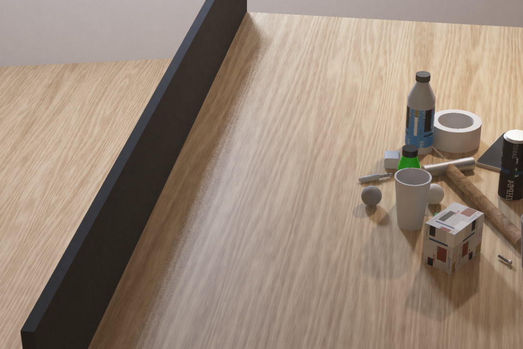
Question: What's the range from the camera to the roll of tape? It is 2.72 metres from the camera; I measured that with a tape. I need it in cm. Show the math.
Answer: Distance from the camera = 272.0 cm, as given
There's nothing to calculate: the depth is 272.0 cm.
